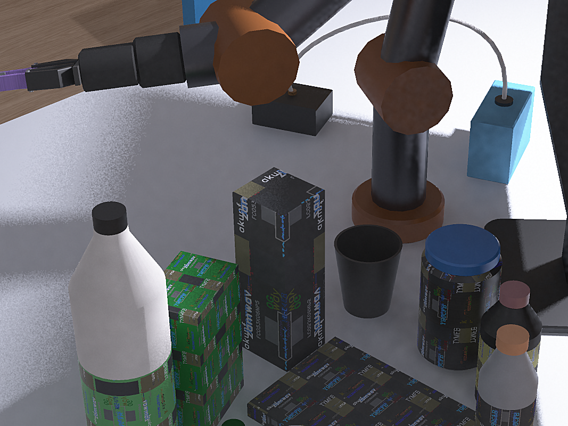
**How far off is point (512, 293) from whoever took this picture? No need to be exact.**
51 inches

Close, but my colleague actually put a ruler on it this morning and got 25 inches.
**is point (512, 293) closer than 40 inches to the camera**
yep

